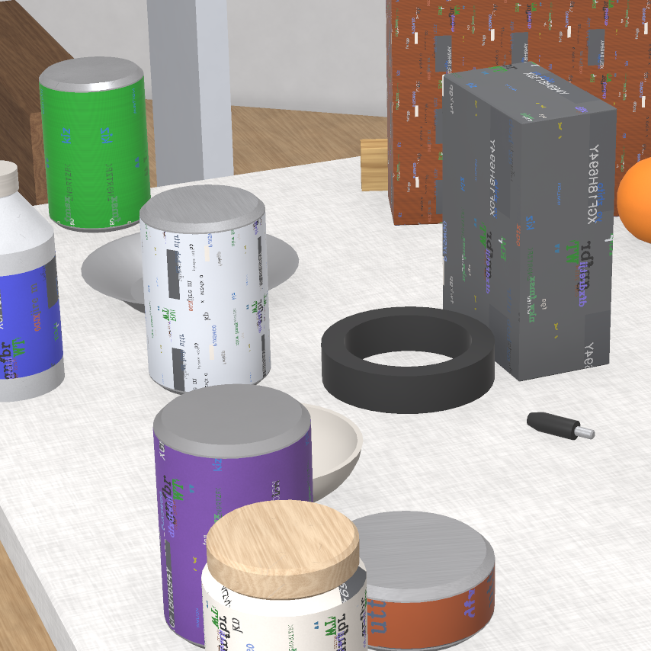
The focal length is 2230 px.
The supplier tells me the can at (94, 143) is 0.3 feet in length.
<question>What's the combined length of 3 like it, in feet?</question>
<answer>0.9 feet.</answer>
